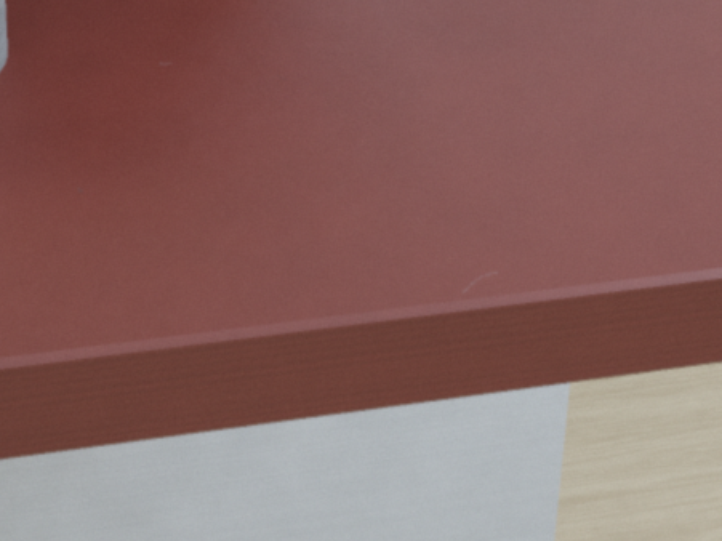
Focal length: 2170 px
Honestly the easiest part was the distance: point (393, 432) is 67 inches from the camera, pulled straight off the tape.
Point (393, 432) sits 67 inches from the camera.
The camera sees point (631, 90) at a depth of 26 inches.
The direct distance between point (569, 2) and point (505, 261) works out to 7 inches.
